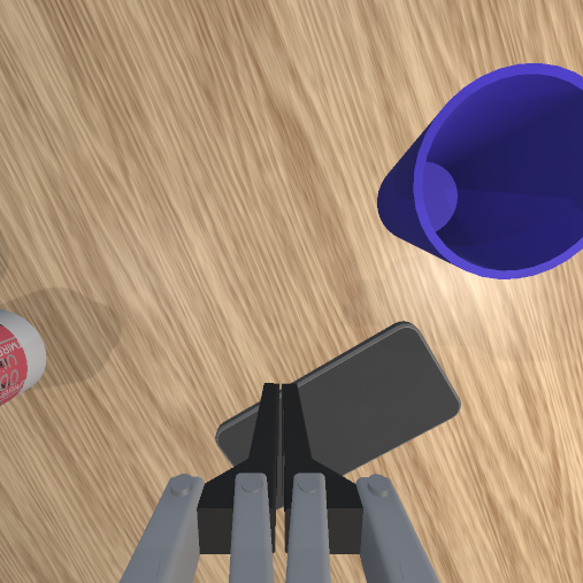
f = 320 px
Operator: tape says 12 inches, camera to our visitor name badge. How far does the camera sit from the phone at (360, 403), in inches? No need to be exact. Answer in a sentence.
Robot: Seen from the camera, the phone at (360, 403) lies at a depth of 8 inches.
